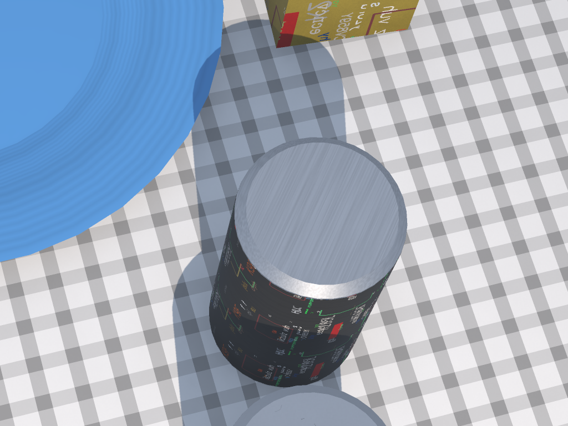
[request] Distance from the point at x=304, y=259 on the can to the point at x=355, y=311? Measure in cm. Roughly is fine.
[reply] 4 cm
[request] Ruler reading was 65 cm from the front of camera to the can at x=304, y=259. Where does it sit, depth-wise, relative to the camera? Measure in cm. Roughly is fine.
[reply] 65 cm
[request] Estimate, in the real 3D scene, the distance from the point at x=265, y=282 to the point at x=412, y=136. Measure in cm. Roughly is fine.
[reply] 18 cm
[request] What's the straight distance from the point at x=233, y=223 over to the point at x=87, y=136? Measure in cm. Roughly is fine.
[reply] 14 cm
